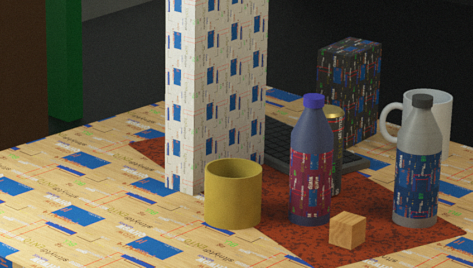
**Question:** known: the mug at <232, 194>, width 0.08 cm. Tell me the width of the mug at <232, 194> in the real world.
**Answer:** About 0.08 meters, going by the photo. Is 0.08 cm a typo?

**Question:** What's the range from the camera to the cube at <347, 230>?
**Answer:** I'd say 2.01 meters.

